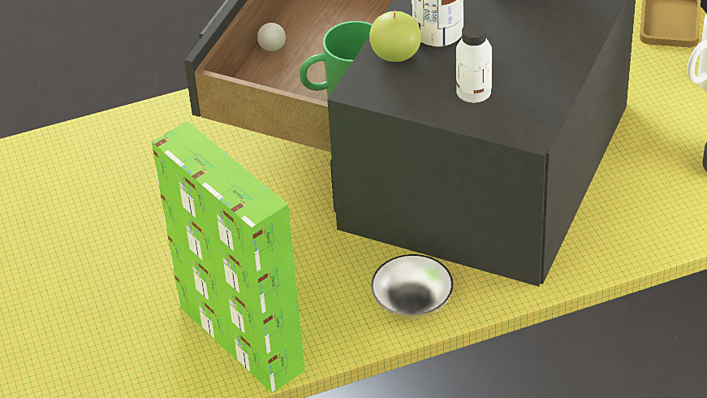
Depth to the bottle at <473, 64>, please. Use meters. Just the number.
2.17
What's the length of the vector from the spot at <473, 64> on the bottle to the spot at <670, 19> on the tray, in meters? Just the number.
0.62
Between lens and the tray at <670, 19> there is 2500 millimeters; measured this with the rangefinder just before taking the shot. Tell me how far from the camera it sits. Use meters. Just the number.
2.5
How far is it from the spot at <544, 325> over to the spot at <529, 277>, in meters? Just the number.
0.87
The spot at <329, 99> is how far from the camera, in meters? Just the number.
2.08
